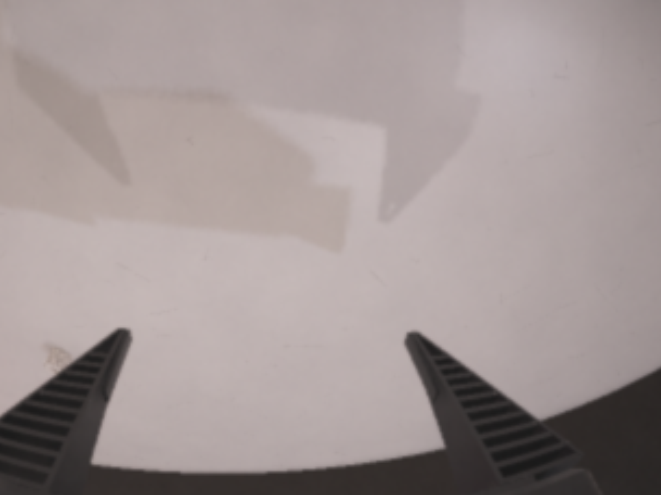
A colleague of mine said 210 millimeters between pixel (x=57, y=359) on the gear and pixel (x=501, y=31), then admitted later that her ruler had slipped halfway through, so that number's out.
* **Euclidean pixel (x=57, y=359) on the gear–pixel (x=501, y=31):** 348 millimeters.
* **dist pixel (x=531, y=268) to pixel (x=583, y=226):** 37 millimeters.
